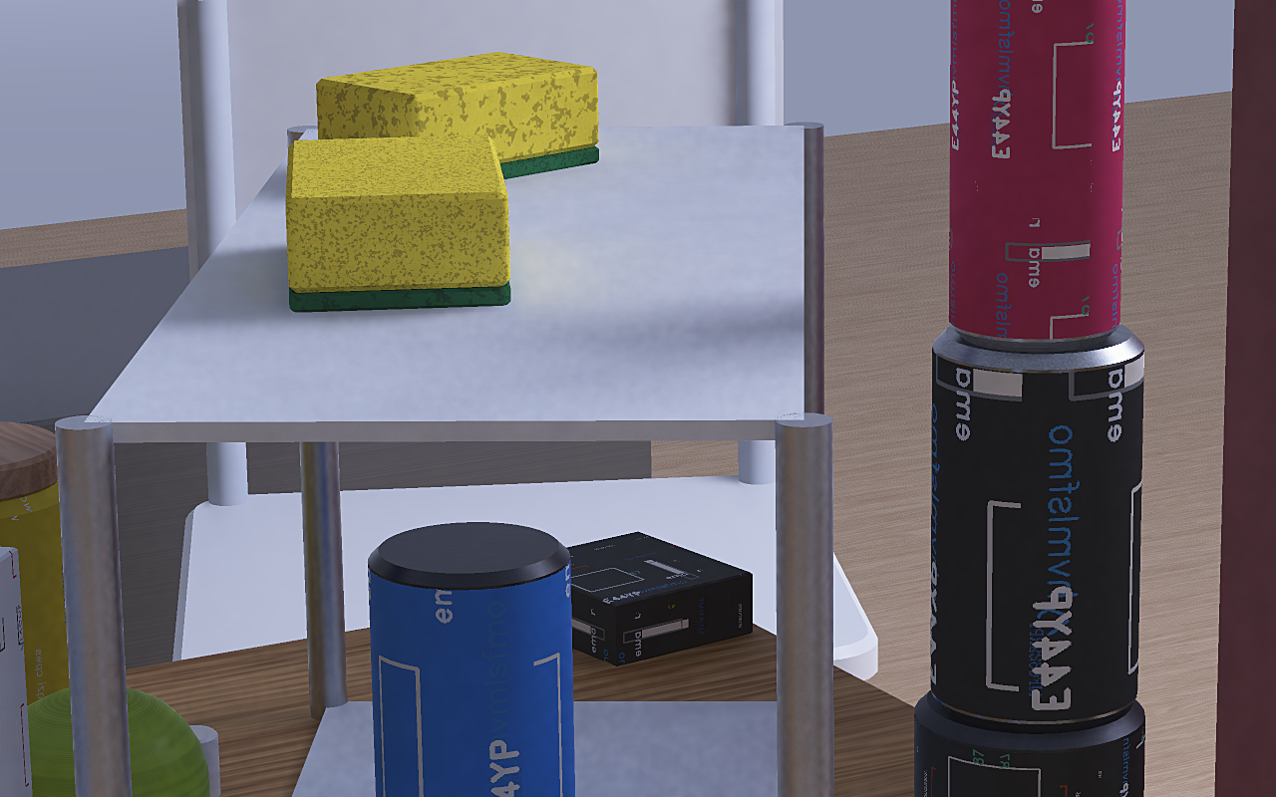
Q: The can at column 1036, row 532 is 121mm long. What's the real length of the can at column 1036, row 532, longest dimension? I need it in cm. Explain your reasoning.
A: True span = 12.1 cm, as given
No estimate is needed, so the answer is 12.1 cm.
